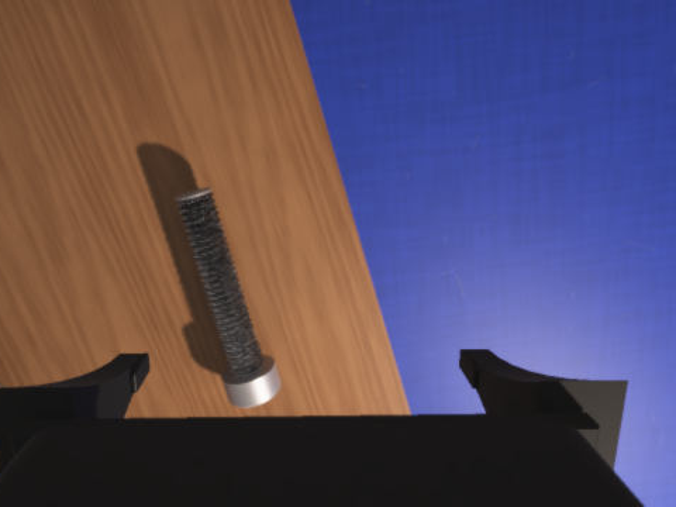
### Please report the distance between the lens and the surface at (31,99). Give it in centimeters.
25.6 centimeters.

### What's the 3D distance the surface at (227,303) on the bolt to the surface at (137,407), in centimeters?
9.8 centimeters.

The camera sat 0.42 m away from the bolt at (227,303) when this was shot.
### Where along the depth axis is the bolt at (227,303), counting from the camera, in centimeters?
42 centimeters.

